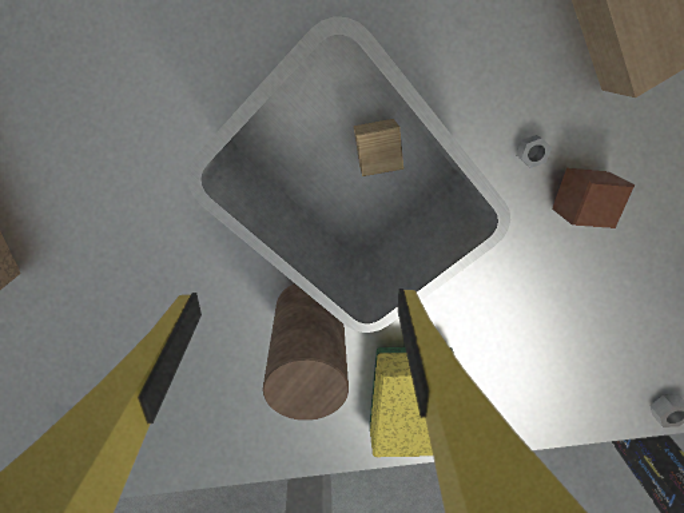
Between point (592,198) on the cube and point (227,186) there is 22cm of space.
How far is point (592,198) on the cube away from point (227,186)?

22cm

